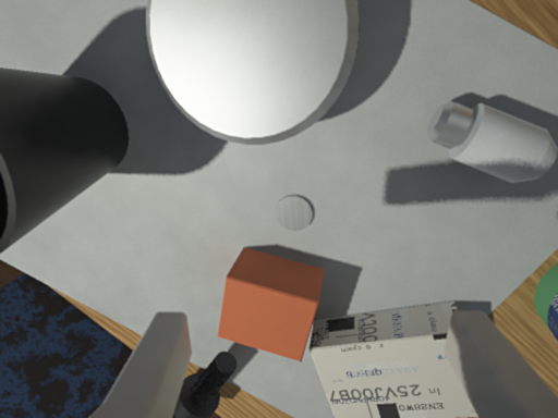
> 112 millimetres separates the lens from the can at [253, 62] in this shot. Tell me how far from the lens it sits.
112 millimetres.
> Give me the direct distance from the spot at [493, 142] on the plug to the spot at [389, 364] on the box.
About 100 millimetres.
